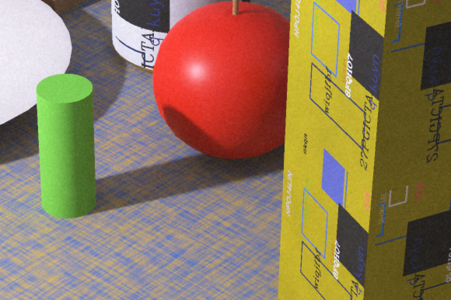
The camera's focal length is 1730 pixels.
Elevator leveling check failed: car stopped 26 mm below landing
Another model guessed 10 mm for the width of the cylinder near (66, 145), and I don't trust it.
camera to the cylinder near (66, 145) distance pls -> 702 mm
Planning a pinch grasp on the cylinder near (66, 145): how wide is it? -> 23 mm
